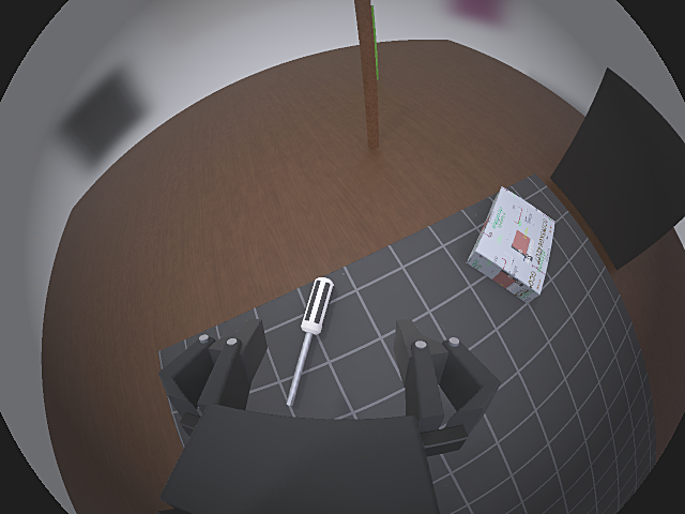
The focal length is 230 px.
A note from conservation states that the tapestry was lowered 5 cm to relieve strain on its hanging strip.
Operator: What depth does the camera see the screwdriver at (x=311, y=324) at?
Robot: 21.6 cm.
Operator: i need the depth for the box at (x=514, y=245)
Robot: Around 21.2 cm.
